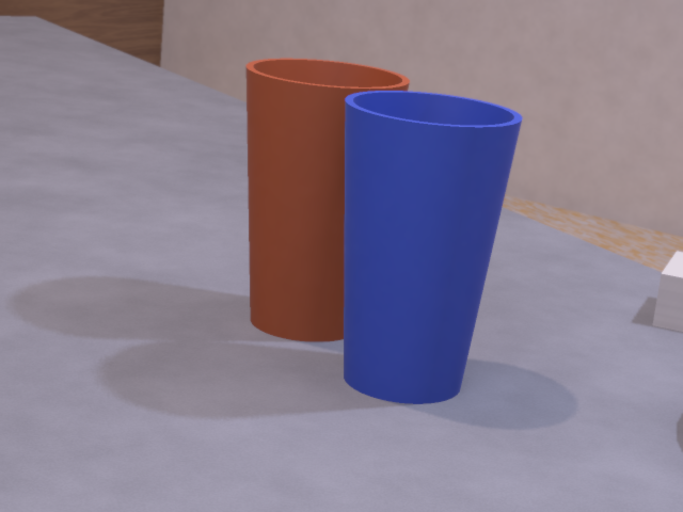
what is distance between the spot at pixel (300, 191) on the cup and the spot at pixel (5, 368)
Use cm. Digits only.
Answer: 13
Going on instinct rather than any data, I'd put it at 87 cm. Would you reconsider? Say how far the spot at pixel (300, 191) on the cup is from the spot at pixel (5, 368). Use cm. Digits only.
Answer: 13
